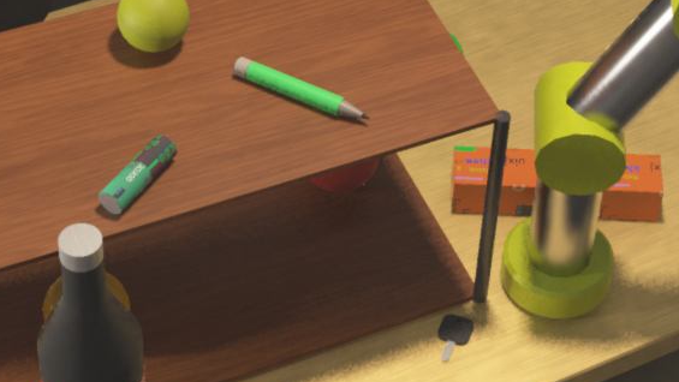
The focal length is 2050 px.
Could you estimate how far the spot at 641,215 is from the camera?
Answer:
1.86 m or so.
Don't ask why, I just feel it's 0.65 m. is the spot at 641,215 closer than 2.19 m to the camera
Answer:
Yes.
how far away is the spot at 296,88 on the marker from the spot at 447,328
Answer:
roughly 0.28 m
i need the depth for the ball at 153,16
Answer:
Estimated at 1.62 m.
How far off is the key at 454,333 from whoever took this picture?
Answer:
Looks like 1.77 m.
